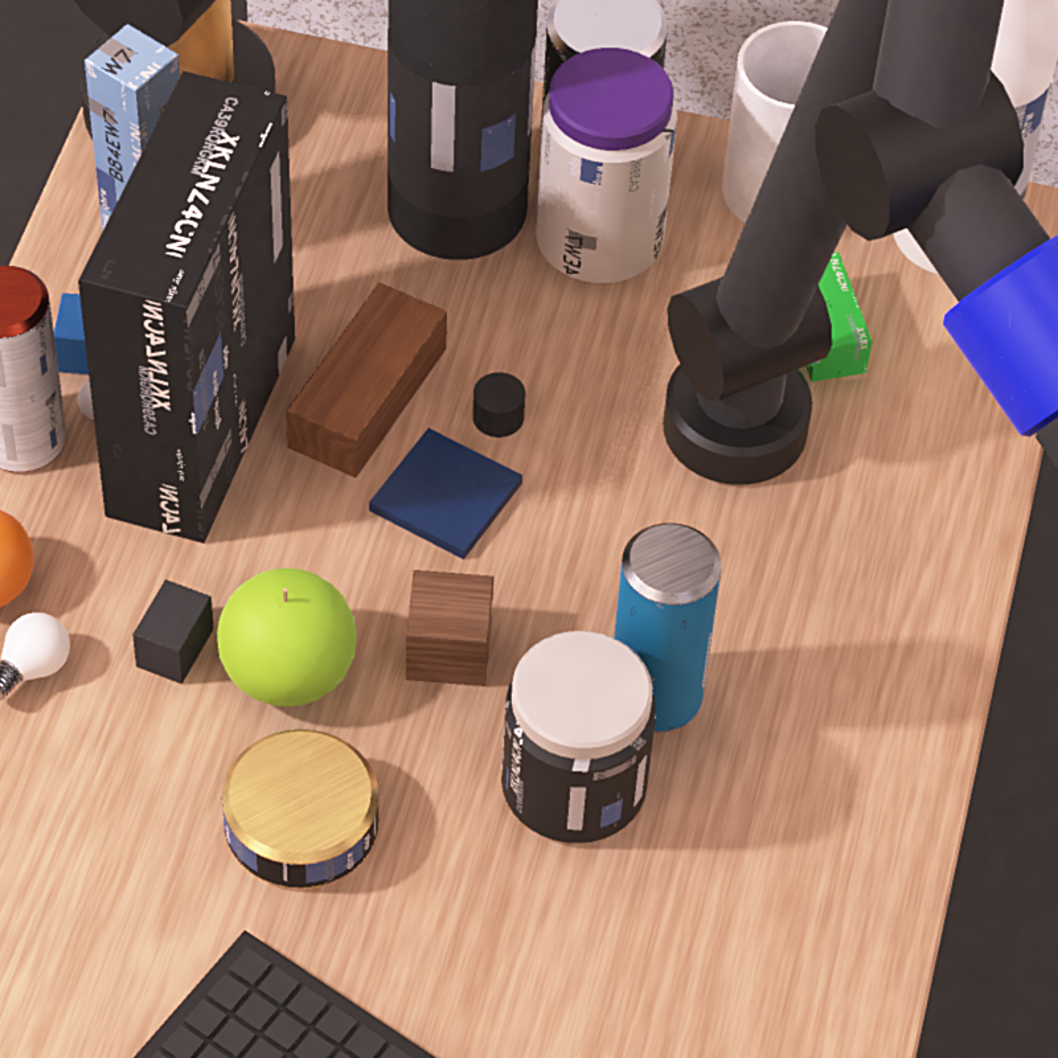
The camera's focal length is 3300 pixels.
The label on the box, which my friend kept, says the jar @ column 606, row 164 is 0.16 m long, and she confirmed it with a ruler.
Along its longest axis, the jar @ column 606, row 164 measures 0.16 m.
